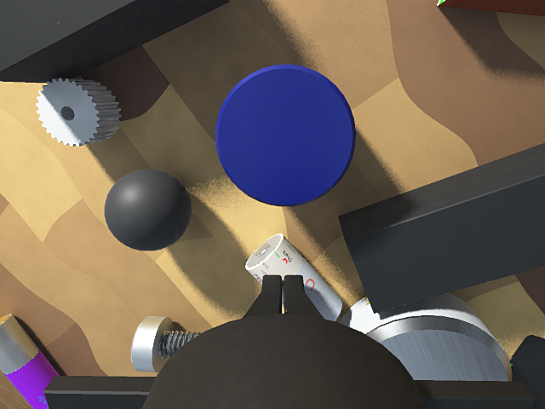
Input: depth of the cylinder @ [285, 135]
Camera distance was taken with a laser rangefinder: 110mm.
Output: 110mm
